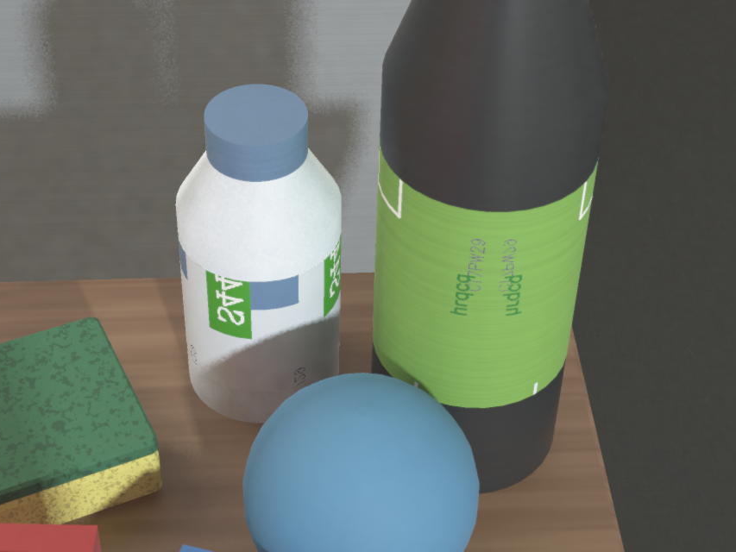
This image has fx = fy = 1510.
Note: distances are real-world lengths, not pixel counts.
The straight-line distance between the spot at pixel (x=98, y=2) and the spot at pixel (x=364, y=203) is 210 millimetres.
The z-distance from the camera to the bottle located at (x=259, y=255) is 441 millimetres.
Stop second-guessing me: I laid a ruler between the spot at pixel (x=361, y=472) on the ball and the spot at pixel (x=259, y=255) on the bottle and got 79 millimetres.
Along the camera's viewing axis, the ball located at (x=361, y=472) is 396 millimetres out.
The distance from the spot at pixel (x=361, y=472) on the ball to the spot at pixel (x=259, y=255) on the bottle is 79 millimetres.
